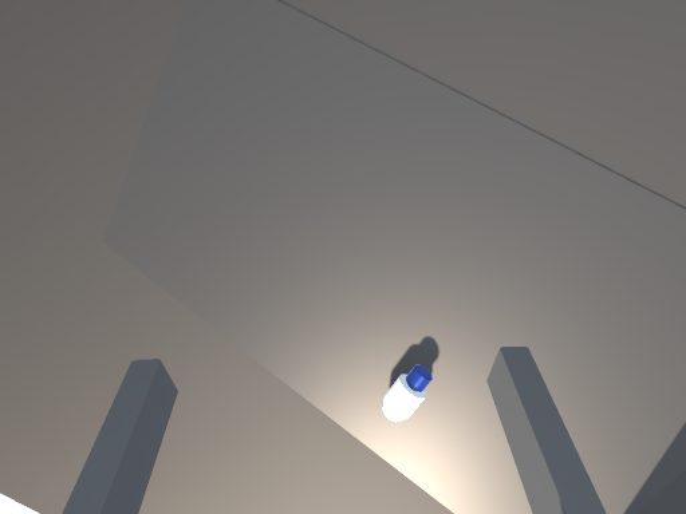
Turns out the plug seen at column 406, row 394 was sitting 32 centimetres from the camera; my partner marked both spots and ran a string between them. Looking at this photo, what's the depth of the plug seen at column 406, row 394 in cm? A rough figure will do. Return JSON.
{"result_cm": 32}

